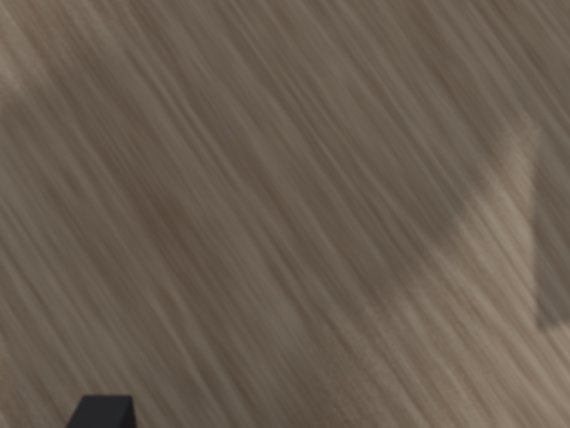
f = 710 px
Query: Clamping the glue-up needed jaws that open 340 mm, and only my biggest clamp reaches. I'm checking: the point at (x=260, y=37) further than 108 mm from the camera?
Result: Yes
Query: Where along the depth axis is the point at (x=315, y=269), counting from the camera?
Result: 139 mm
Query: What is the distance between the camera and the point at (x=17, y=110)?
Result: 136 mm
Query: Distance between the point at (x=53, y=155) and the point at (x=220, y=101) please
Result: 34 mm
